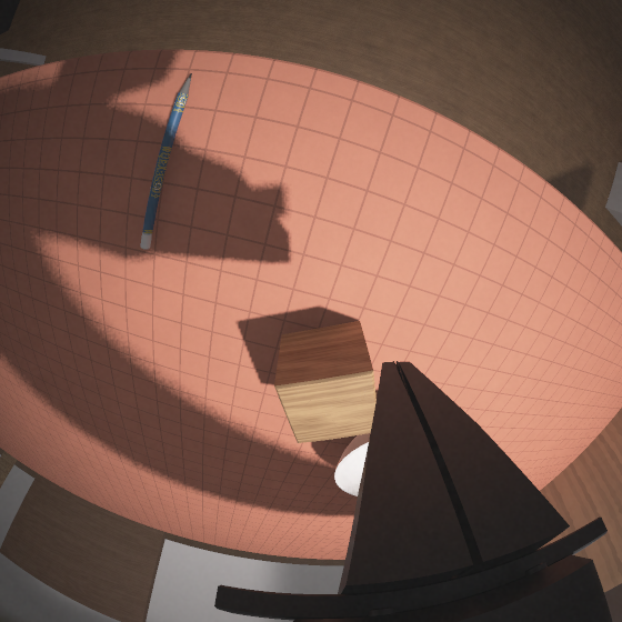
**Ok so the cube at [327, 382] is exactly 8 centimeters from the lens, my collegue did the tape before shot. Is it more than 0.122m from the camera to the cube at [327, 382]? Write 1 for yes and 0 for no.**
0

